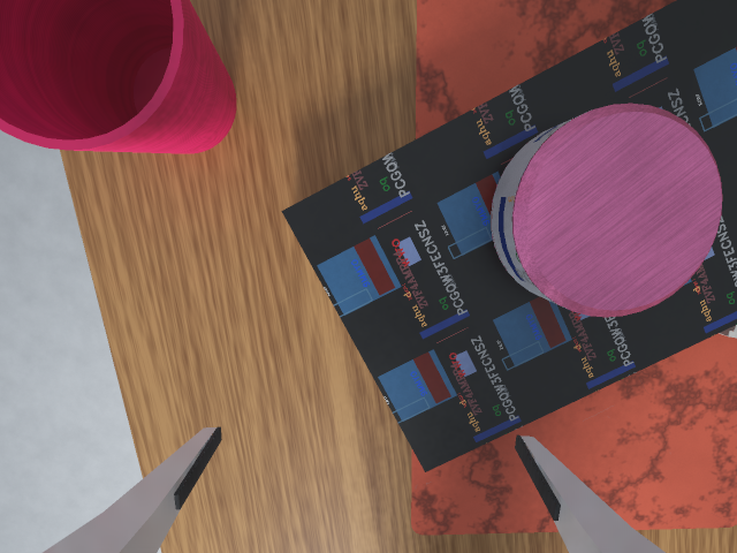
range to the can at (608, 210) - 147 millimetres.
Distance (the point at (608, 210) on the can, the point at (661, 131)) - 34 millimetres.
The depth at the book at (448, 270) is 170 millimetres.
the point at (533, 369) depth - 179 millimetres.
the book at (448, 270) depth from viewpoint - 170 millimetres.
